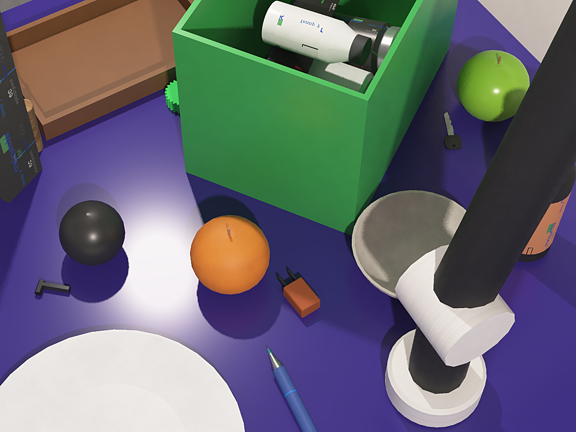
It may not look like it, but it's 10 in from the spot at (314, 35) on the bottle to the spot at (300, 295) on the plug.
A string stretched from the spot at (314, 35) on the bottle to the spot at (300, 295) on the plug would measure 10 in.
